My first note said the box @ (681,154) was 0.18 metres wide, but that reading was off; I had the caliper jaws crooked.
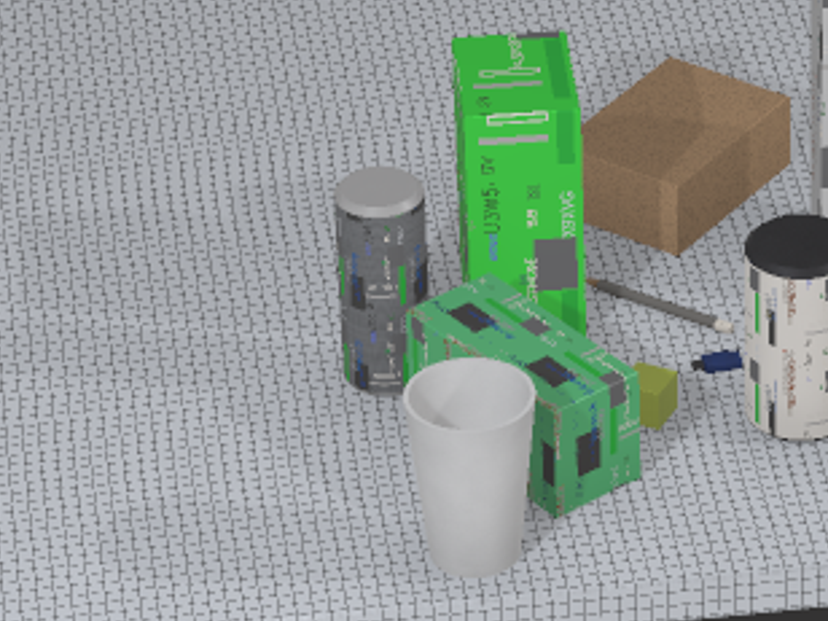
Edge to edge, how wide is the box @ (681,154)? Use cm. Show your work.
Depth ≈ 335.8 cm
Opposite edges: (589, 223), (755, 87)
Size in pixels = √((755 - 589)² + (223 - 87)²) = 215 px
Focal length ≈ 5380 px
Physical size = depth × size in pixels / focal length = 335.8 × 215 / 5380 = 13.4 cm
